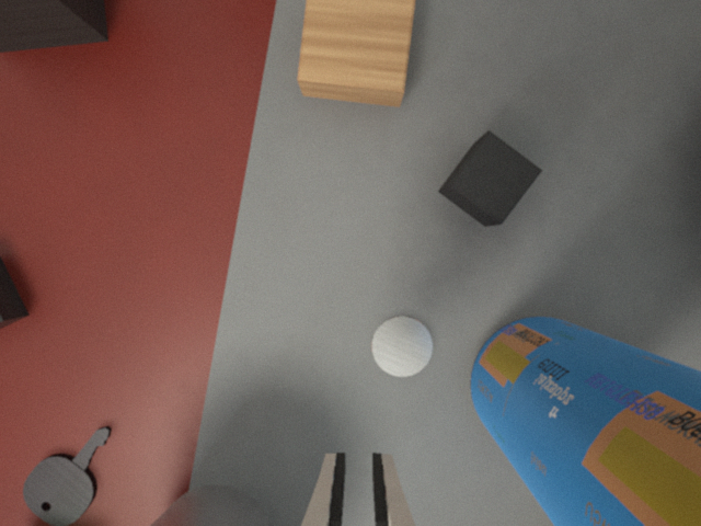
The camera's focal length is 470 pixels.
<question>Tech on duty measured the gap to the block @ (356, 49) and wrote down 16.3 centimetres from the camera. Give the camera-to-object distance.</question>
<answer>16.3 centimetres</answer>
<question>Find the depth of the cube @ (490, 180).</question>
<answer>16 centimetres</answer>
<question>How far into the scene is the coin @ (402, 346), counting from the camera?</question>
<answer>18.4 centimetres</answer>
